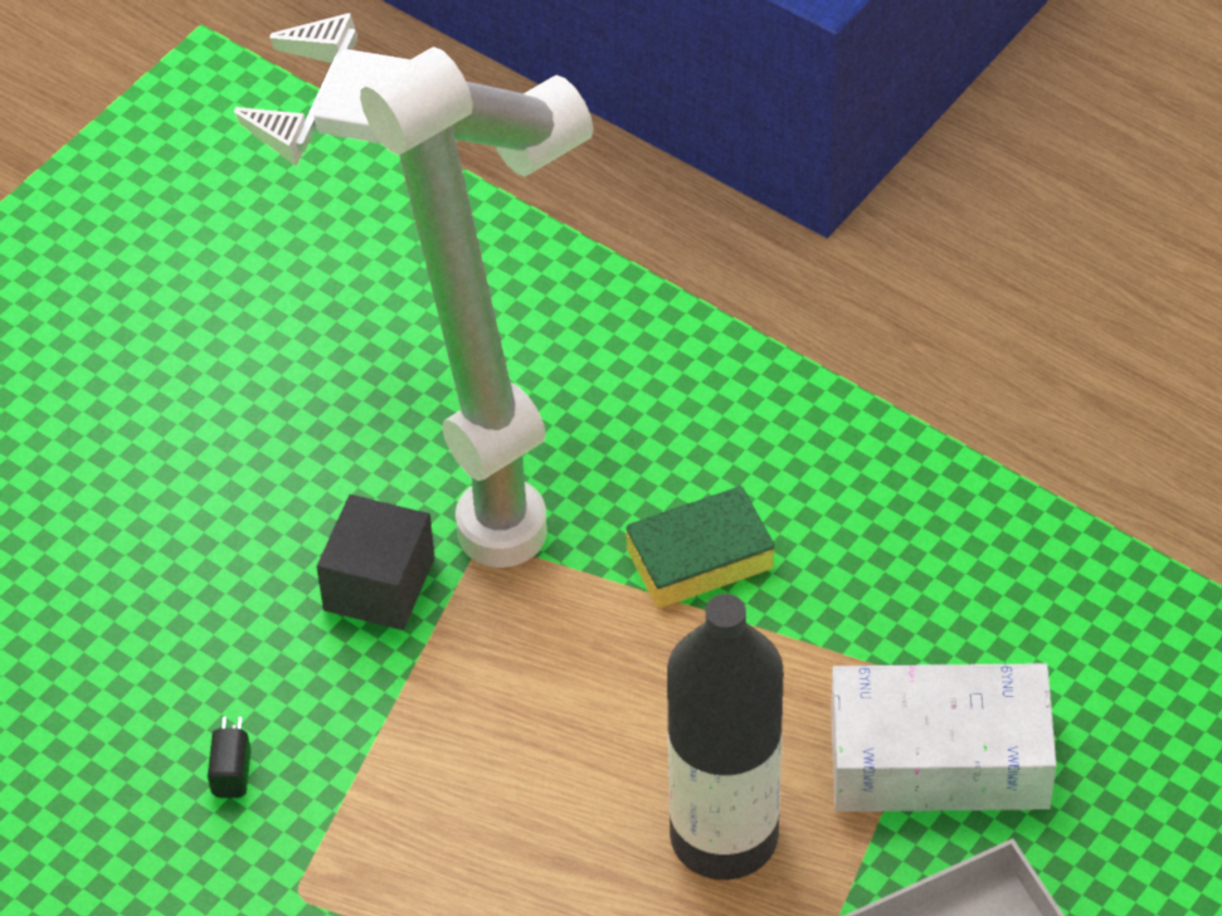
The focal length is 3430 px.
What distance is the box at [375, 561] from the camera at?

2.84m

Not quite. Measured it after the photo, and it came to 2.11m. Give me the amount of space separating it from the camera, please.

2.11m

